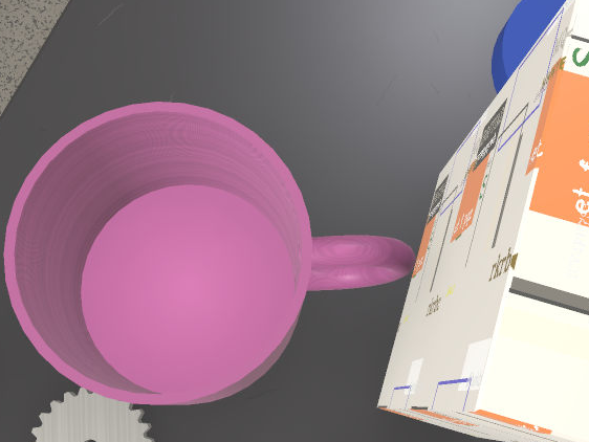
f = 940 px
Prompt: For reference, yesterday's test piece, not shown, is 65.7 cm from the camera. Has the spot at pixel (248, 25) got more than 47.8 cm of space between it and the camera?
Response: No

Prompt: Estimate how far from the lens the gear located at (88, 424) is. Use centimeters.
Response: Approximately 35.2 cm

